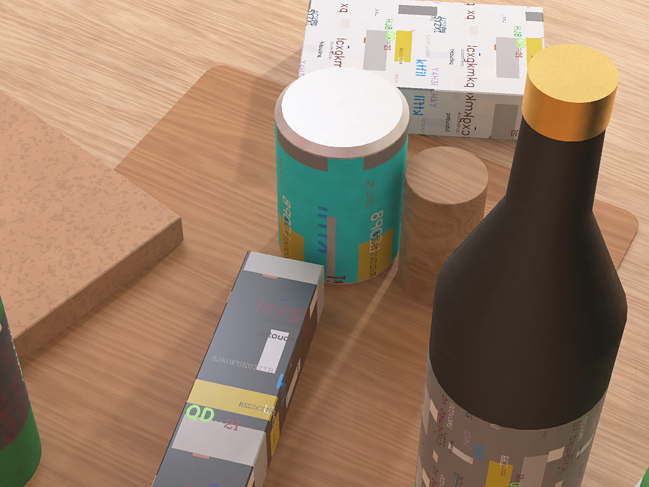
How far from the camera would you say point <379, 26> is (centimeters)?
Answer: 86.3 centimetres
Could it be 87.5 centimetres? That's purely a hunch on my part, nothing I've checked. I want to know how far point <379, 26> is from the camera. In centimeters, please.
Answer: 86.3 centimetres
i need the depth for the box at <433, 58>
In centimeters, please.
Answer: 84.1 centimetres
